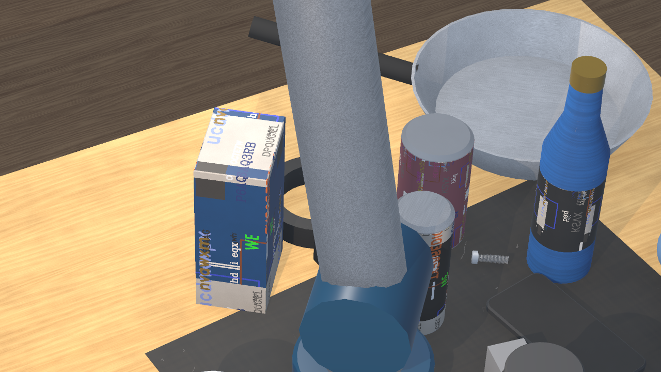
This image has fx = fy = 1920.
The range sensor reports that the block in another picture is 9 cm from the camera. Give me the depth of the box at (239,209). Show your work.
True span ~ 18.2 cm
Edges: (236, 309), (240, 110)
Apparent span = sqrt((240 - 236)**2 + (309 - 110)**2) = 199 px
Depth = focal length * true span / apparent span = 1920 * 18.2 / 199 = 175.6 cm
